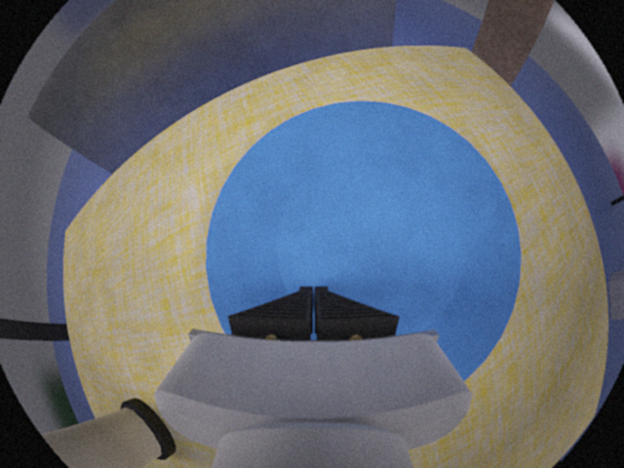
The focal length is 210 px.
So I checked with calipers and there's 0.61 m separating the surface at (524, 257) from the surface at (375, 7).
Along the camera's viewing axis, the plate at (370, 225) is 0.15 m out.
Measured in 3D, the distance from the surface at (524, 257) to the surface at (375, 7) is 0.61 m.
